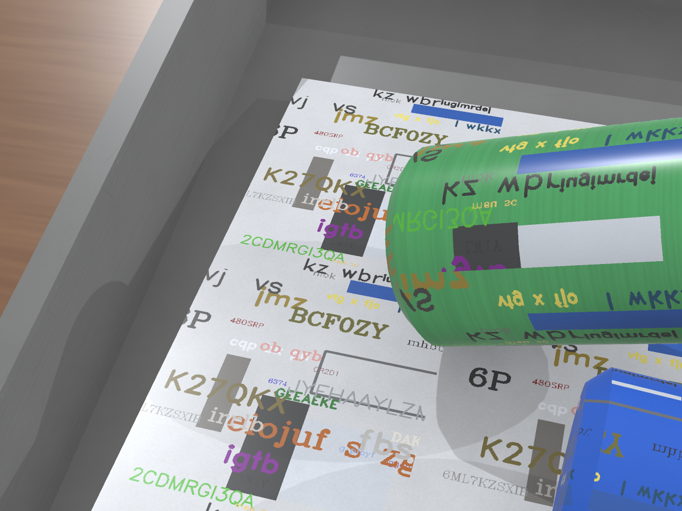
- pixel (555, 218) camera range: 32.7 cm.
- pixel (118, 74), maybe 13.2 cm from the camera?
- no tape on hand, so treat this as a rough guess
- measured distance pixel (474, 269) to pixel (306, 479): 9 cm.
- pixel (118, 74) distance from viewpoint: 54.6 cm.
